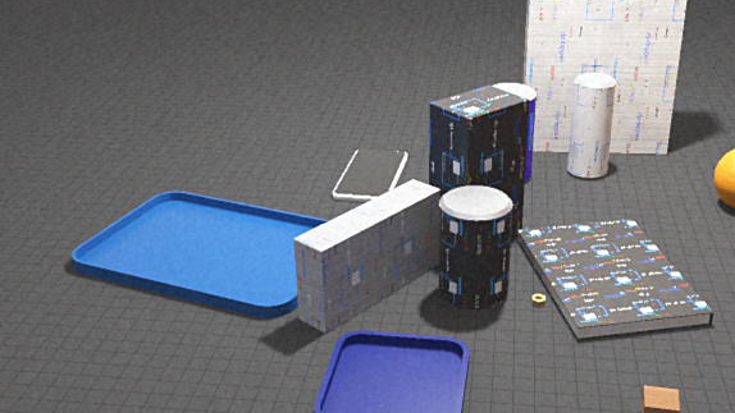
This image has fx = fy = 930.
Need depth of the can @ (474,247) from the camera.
91.9 cm
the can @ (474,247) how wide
7.1 cm
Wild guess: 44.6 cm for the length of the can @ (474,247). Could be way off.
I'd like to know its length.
12.6 cm
